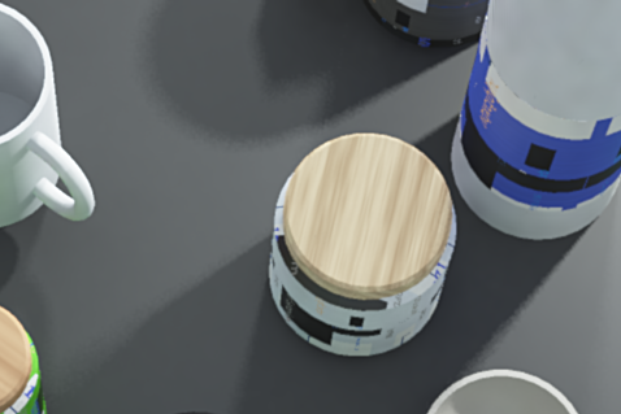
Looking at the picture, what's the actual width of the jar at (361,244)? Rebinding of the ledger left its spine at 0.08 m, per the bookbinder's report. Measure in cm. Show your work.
Distance ≈ 124.0 cm
Opposite edges: (272, 232), (450, 257)
Apparent size = √((450 − 272)² + (257 − 232)²) = 180 px
Focal length ≈ 2570 px
True size = distance × apparent size ÷ focal length = 124.0 × 180 ÷ 2570 = 8.7 cm
